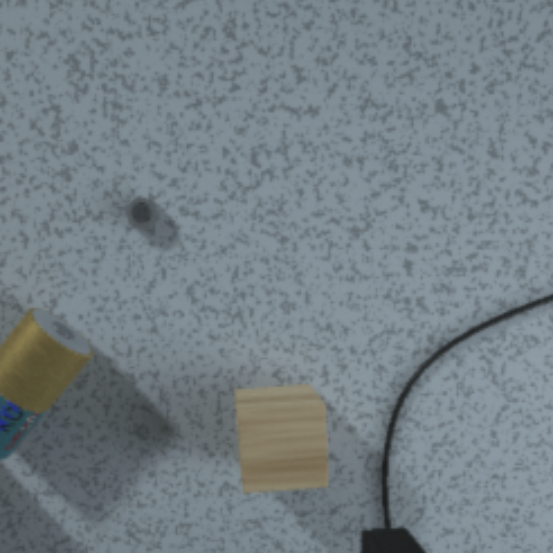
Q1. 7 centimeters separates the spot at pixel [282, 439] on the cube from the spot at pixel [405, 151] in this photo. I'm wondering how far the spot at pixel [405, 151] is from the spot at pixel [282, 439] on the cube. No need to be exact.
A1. 7 centimeters

